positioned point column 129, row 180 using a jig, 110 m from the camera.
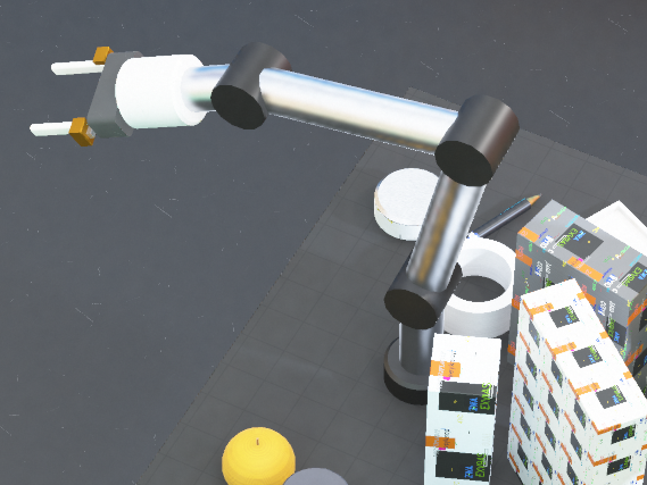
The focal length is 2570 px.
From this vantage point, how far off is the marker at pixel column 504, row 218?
2.89 m
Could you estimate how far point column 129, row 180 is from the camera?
I think there's been a mix-up: it looks like 4.08 m, not 110 m.
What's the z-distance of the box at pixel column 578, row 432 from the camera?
2.44 m
